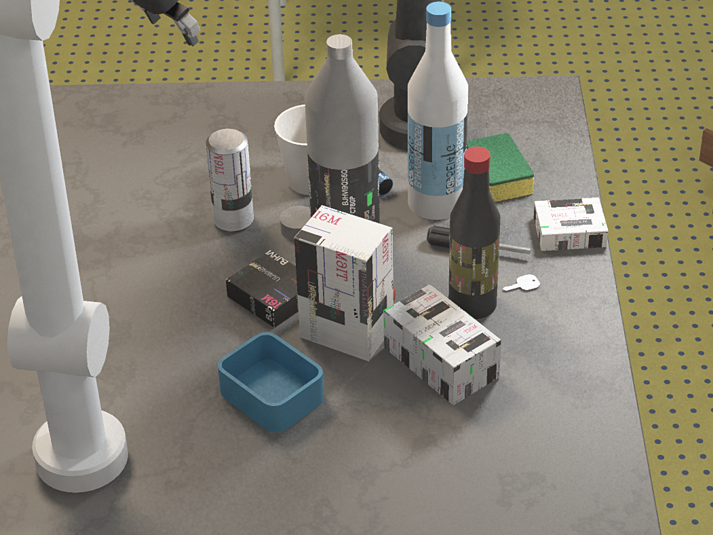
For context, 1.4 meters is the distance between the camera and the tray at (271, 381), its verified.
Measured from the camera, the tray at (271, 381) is 1.4 meters away.
